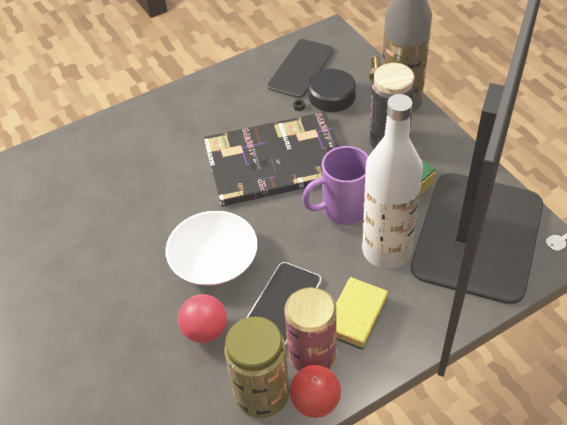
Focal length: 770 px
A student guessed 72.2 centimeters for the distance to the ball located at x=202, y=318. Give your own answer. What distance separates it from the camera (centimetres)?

It's roughly 104.1 centimeters from the lens.

